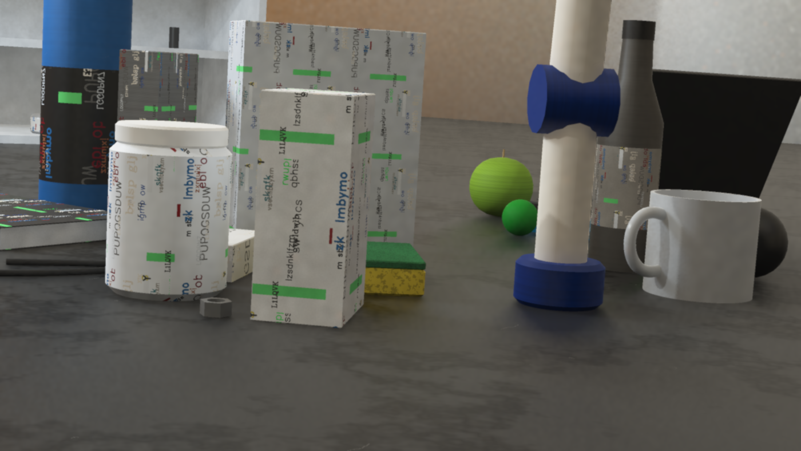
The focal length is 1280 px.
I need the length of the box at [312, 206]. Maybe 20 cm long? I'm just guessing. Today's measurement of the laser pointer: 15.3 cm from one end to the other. Probably 15.6 cm.
